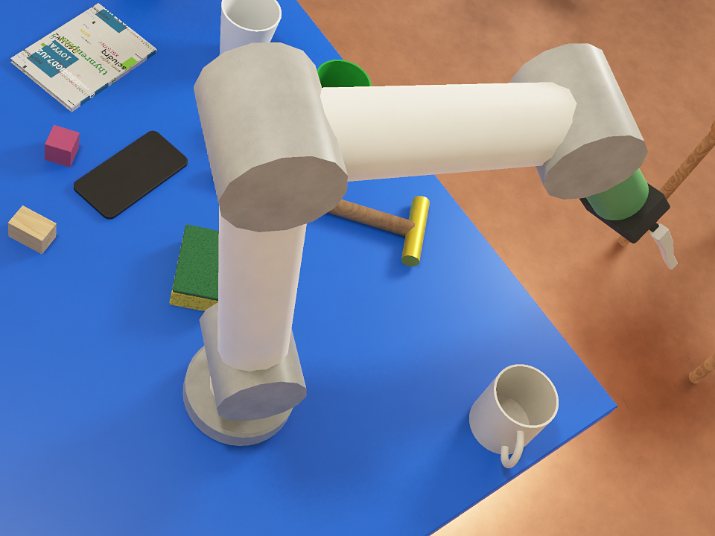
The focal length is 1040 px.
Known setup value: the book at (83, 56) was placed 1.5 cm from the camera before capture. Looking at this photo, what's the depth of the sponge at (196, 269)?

Close to 1.364 metres.

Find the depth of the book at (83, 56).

It looks closer to 1.539 metres, so I'd double-check that 1.5 cm.

